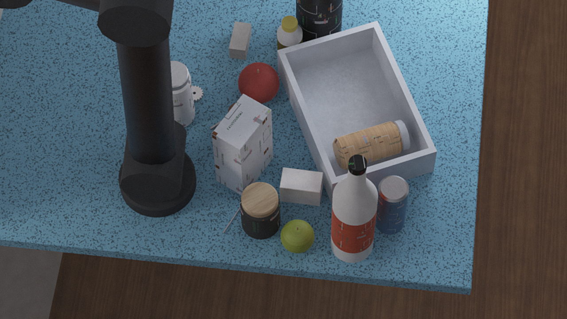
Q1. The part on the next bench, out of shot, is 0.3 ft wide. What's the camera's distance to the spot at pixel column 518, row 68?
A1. Estimated at 12.5 ft.

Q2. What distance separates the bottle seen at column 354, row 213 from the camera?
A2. The depth is 7.7 ft.

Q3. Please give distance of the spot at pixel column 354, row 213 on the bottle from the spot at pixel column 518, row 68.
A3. It comes to 5.2 ft.

